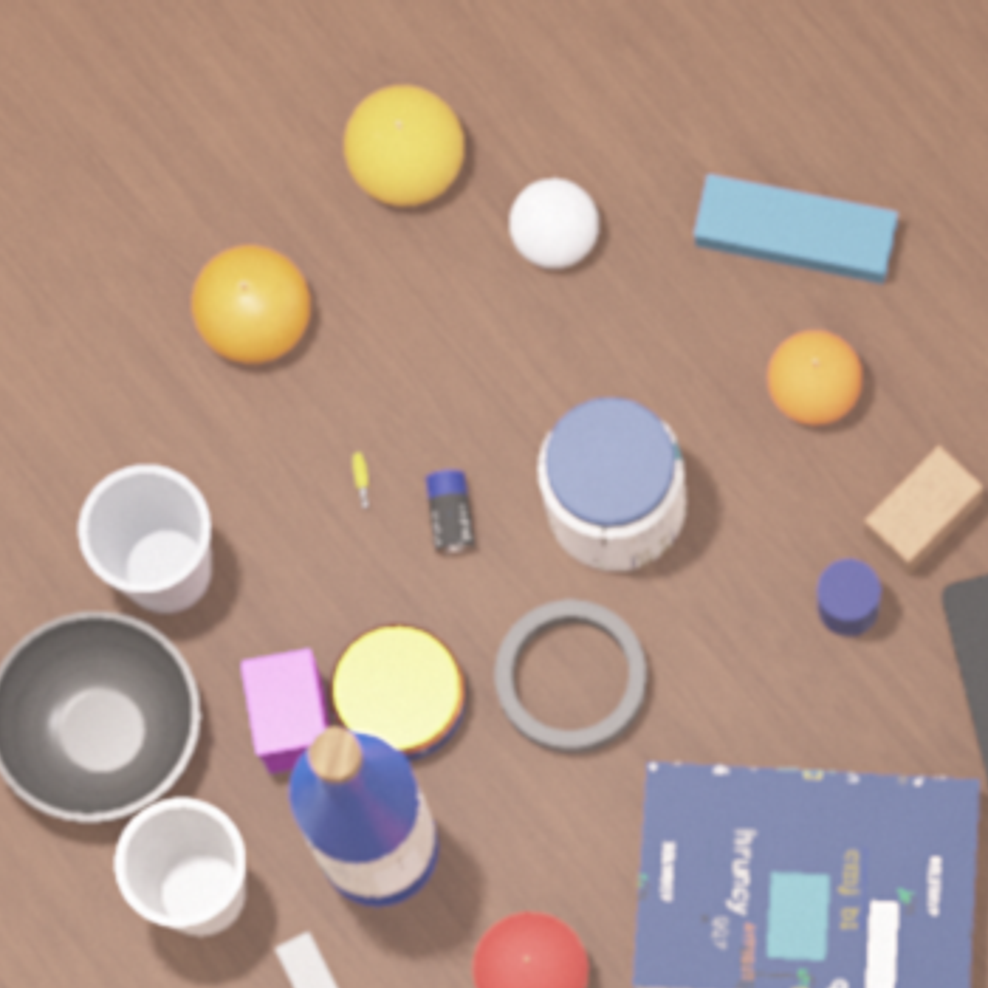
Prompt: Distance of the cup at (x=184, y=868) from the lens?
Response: 3.11 m

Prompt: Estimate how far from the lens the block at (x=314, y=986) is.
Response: 3.08 m

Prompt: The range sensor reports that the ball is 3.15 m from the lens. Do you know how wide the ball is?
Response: 0.05 m

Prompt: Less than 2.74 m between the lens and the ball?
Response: No

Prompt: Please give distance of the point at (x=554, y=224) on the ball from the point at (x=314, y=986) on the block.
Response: 0.51 m

